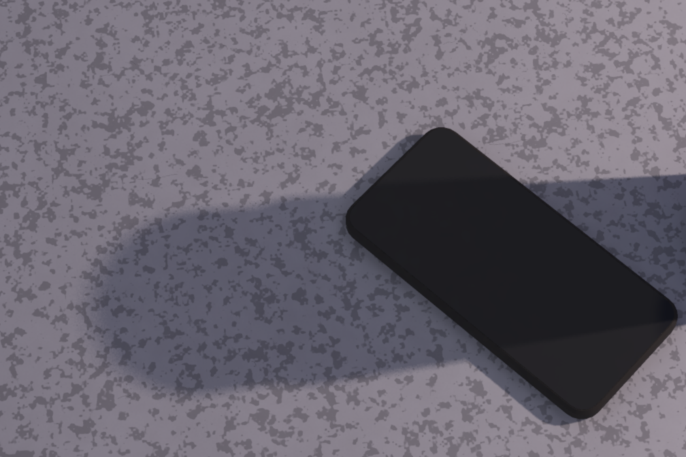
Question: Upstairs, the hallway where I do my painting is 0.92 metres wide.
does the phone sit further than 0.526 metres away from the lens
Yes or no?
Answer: Yes

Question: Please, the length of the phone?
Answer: 0.147 metres

